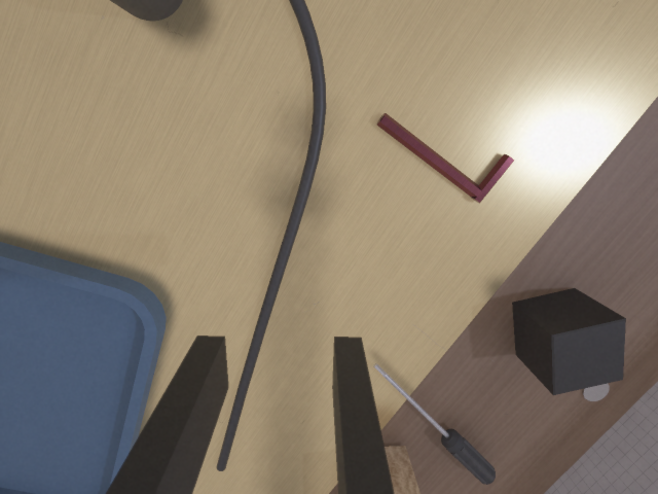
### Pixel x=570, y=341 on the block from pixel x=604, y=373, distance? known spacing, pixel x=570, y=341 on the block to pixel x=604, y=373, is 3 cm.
3 cm

